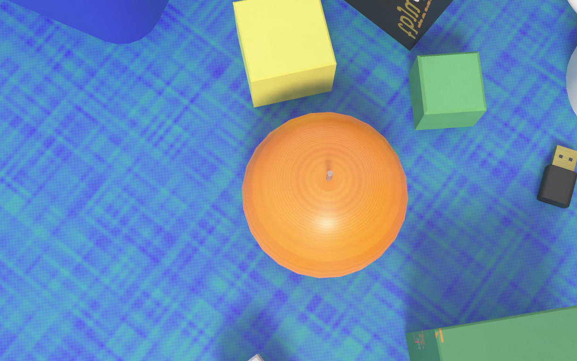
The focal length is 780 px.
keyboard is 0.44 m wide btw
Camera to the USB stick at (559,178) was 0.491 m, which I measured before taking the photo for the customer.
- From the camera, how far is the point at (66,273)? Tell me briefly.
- 0.487 m.
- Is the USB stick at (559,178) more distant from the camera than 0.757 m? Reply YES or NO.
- NO
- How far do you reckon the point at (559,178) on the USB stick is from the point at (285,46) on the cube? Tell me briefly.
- Straight line: 0.19 m.
